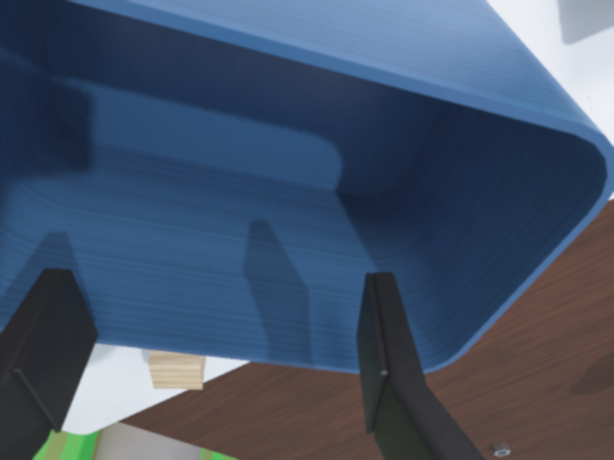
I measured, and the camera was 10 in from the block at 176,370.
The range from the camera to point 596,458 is 17.9 in.
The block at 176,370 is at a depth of 10 in.
